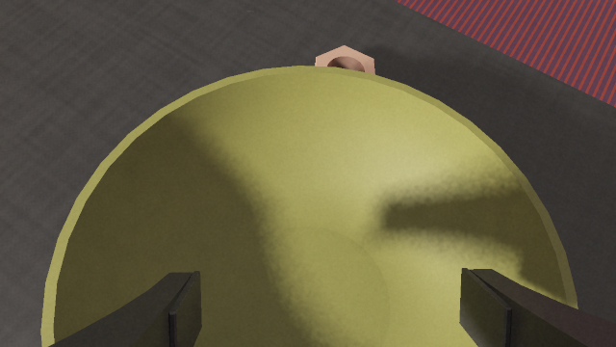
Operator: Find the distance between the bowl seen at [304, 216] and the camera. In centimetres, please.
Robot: 18.5 cm.
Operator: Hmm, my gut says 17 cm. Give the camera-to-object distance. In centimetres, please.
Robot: 18.5 cm.
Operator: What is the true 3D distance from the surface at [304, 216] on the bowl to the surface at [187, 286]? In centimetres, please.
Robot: 7.9 cm.
